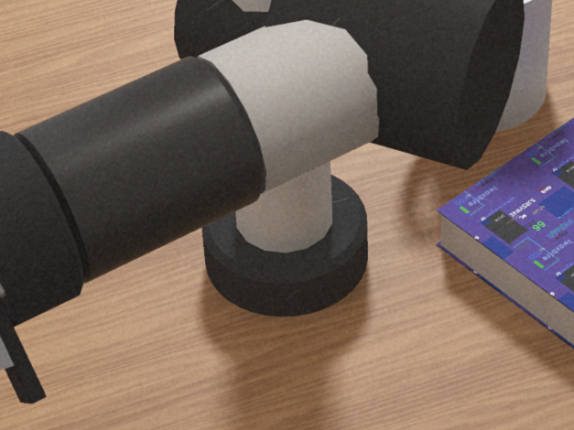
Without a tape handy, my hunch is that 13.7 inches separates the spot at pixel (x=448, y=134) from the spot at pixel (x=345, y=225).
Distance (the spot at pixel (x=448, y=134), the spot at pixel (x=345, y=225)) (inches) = 16.5
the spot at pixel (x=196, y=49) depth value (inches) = 40.5
